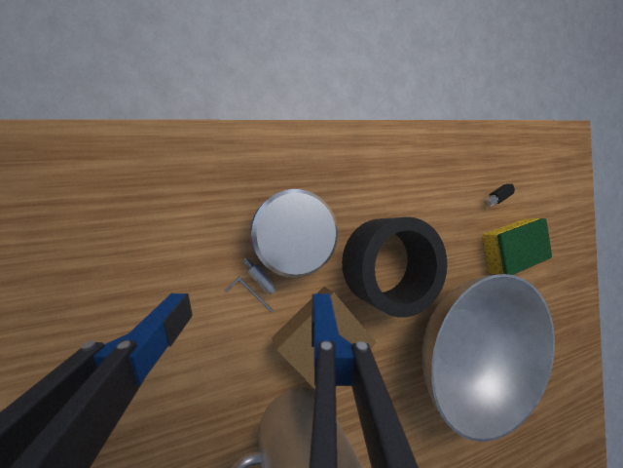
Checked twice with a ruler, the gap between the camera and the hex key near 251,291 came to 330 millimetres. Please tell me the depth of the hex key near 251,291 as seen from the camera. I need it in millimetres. 330 millimetres
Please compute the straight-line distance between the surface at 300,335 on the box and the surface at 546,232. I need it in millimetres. 476 millimetres
